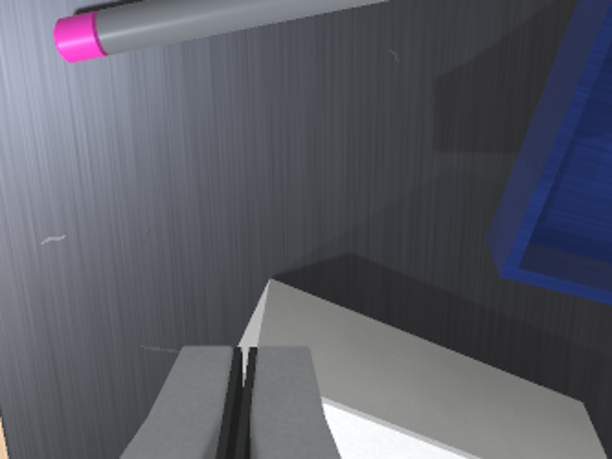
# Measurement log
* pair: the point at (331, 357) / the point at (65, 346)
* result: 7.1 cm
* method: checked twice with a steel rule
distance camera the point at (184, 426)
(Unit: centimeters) That's 8.4 cm.
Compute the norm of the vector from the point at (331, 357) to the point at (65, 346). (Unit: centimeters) From what you told me, 7.1 cm.
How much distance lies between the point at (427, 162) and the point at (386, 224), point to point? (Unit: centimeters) 1.7 cm
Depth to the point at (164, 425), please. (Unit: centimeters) 8.5 cm from the camera.
